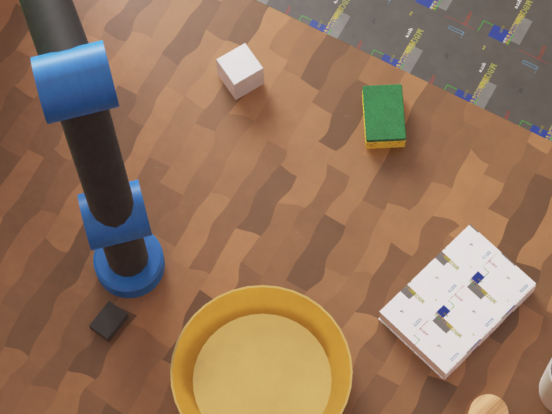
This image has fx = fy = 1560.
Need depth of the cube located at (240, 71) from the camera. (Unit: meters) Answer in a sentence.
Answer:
Relative to the camera, the cube located at (240, 71) sits at a depth of 2.21 m.
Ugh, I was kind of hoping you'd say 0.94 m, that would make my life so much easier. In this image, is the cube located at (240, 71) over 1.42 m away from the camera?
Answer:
yes
